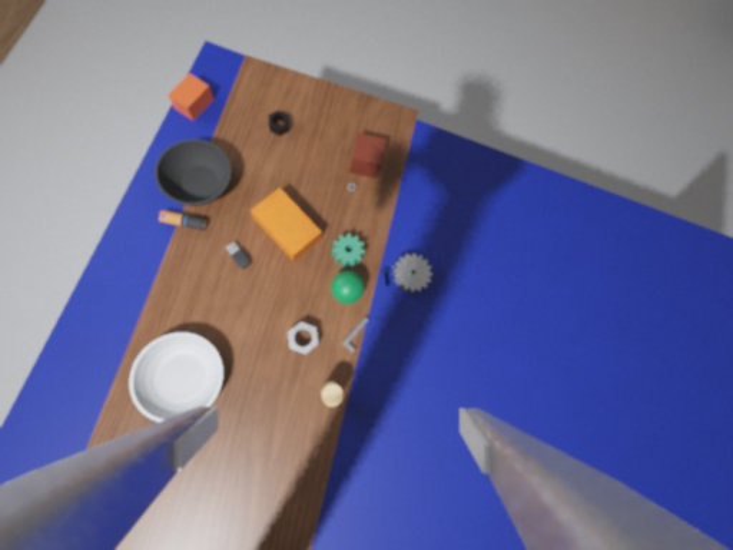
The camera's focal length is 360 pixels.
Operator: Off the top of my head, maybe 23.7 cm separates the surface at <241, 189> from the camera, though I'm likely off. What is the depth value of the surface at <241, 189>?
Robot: Around 45.6 cm.
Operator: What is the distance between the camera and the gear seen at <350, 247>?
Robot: That's 44.5 cm.
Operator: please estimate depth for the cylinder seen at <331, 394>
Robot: That's 38.2 cm.
